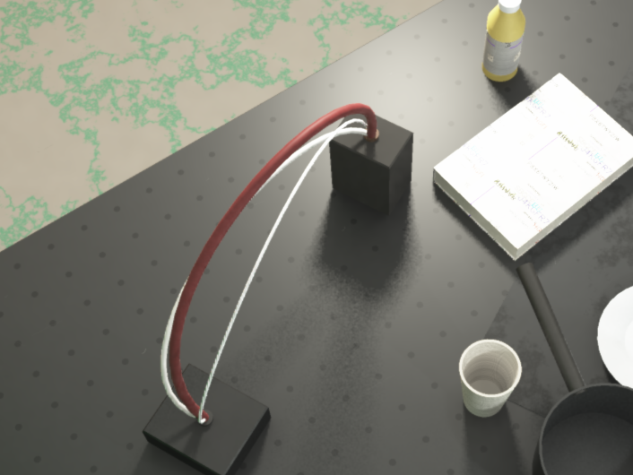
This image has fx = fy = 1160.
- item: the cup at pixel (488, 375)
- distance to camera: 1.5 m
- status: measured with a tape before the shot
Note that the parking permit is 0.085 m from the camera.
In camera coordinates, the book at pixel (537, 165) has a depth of 1.62 m.
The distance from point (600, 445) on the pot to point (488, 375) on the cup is 0.17 m.
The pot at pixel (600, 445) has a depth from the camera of 1.46 m.
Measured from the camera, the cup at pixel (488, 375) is 1.5 m away.
